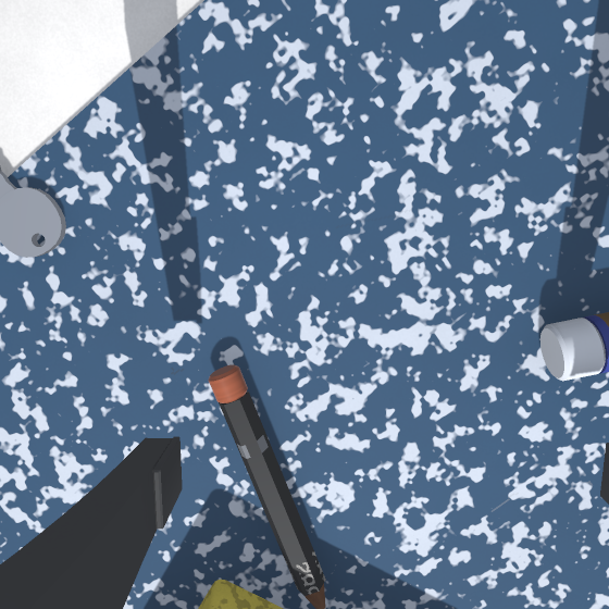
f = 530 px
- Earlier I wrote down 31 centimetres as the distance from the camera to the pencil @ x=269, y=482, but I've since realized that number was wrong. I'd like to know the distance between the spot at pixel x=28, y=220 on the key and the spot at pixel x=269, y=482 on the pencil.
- 11 centimetres
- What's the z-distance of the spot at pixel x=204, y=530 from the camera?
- 18 centimetres
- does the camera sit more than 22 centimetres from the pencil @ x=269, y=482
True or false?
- false
